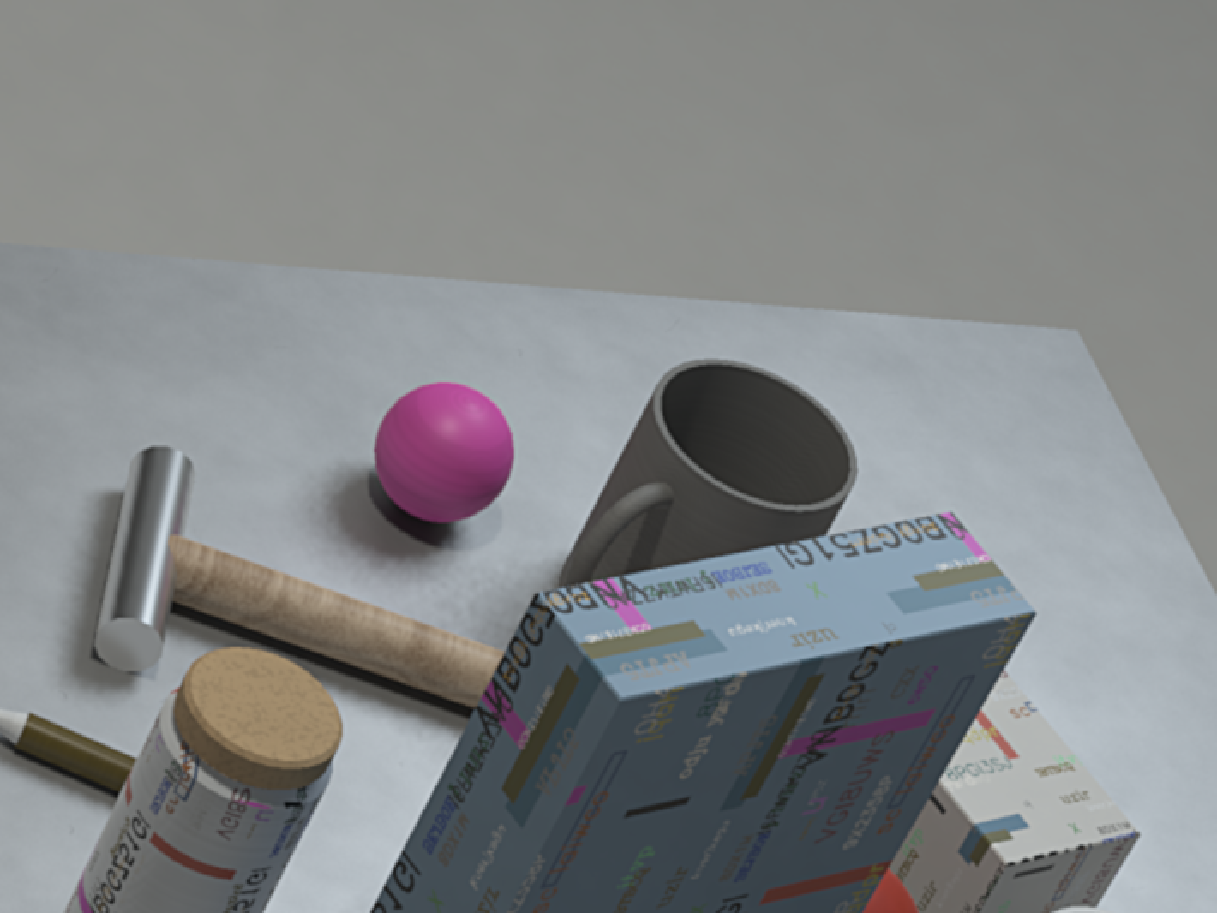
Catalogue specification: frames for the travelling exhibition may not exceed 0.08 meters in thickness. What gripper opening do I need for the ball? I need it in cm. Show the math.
Depth ≈ 286.1 cm
Edges: (395, 501), (493, 402)
Size in pixels = sqrt((493 - 395)^2 + (501 - 402)^2) = 139 px
Focal length ≈ 7110 px
Actual size = depth * size in pixels / focal length = 286.1 * 139 / 7110 = 5.6 cm
